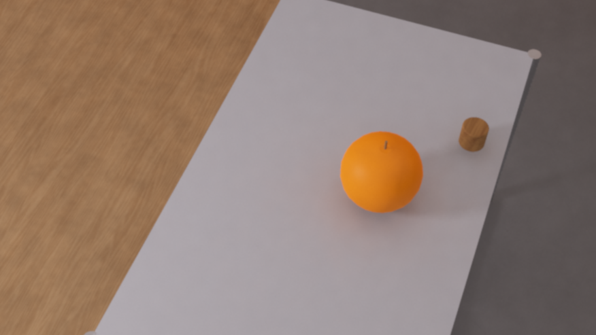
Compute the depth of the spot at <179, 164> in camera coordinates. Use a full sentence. The camera sees the spot at <179, 164> at a depth of 205.2 centimeters.
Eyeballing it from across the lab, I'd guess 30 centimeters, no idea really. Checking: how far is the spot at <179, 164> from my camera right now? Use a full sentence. In camera coordinates, the spot at <179, 164> has a depth of 205.2 centimeters.
